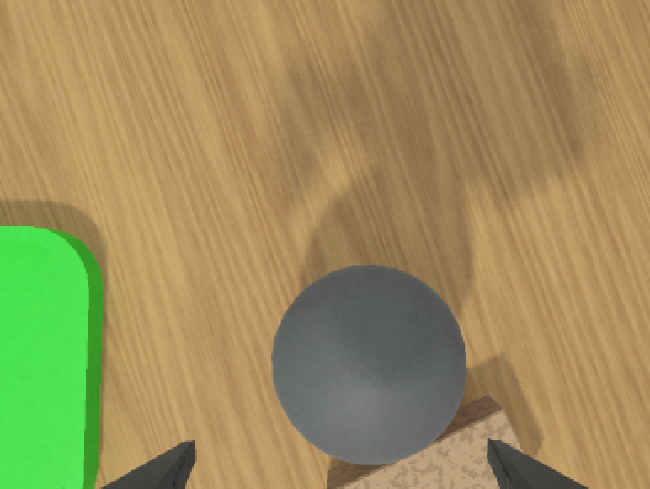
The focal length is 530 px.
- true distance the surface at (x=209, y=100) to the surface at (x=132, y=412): 5.7 inches.
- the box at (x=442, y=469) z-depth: 8.3 inches.
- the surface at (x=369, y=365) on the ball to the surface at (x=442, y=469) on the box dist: 3 inches.
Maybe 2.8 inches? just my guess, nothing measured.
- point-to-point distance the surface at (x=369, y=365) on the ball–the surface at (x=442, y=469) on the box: 3 inches.
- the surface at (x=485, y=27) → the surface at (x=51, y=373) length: 9.8 inches.
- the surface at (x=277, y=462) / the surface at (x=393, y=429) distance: 3.5 inches.
